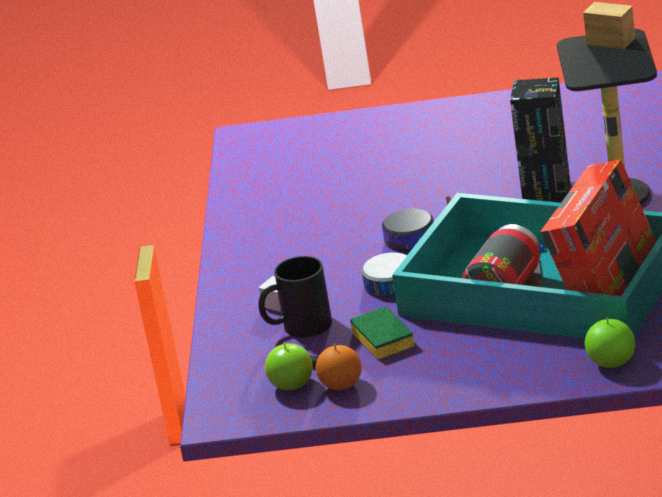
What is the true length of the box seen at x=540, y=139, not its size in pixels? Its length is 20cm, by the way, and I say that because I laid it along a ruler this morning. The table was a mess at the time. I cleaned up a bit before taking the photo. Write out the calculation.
Physical span ≈ 20.0 cm (your figure)
There's nothing to calculate: the length is 20.0 cm.
